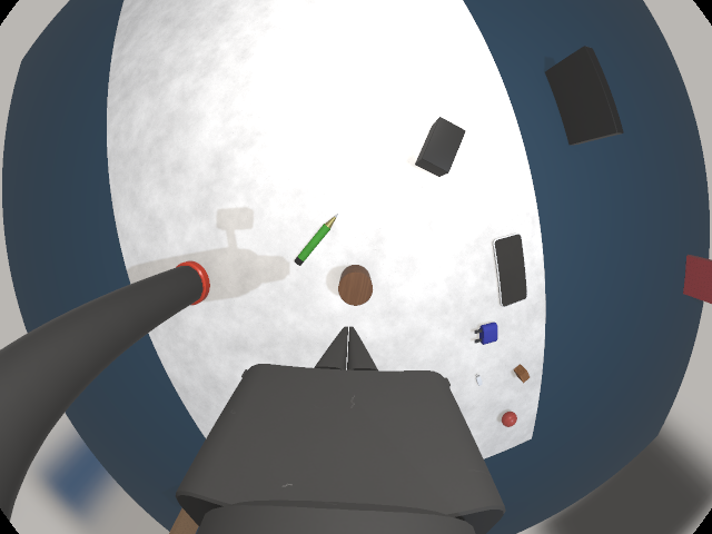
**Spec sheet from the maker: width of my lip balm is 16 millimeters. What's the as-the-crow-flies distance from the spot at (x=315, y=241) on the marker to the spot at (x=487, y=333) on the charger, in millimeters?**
About 379 millimeters.

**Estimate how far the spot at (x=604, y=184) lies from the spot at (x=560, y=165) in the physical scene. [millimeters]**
About 463 millimeters.

